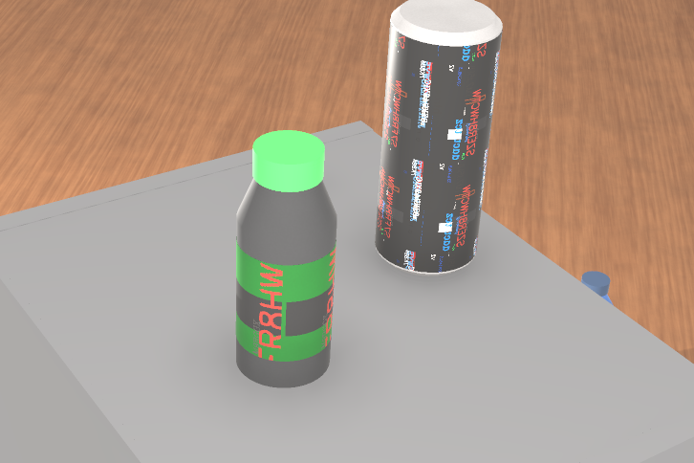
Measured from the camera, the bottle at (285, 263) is 561 millimetres away.
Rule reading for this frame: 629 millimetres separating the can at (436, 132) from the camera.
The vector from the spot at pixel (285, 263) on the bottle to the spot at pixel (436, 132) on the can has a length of 114 millimetres.
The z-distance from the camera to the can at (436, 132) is 629 millimetres.
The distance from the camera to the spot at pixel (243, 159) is 770 millimetres.
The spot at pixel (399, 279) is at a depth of 673 millimetres.
